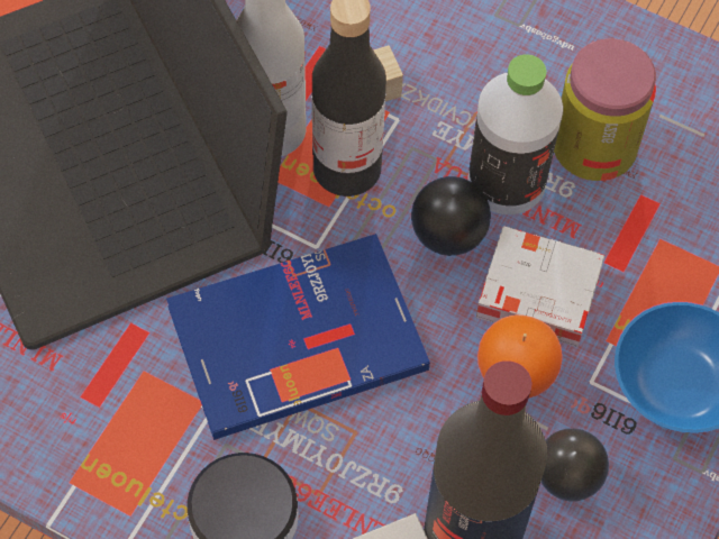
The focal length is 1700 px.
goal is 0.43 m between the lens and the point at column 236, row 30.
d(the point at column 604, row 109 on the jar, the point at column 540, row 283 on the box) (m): 0.15
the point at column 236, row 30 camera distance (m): 1.3
